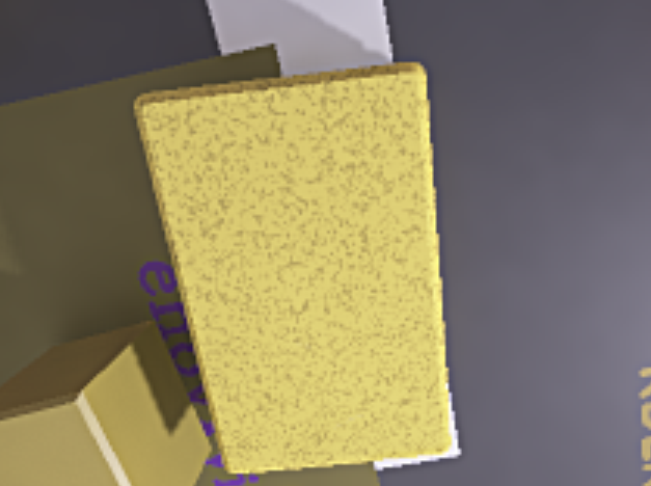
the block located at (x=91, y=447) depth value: 0.131 m
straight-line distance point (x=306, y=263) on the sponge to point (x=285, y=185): 0.017 m
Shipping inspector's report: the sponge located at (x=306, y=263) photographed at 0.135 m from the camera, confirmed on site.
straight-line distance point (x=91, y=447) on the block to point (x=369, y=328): 0.066 m
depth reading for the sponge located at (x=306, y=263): 0.135 m
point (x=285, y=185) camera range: 0.132 m
